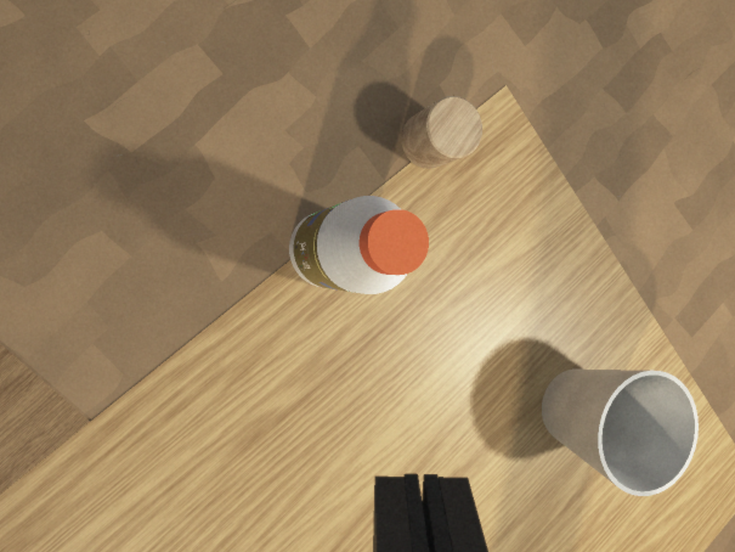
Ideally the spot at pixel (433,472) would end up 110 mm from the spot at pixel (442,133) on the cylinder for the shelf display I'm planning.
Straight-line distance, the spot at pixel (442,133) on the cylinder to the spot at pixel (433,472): 237 mm.
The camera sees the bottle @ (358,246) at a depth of 276 mm.
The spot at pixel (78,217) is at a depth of 343 mm.
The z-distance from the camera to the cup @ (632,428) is 434 mm.
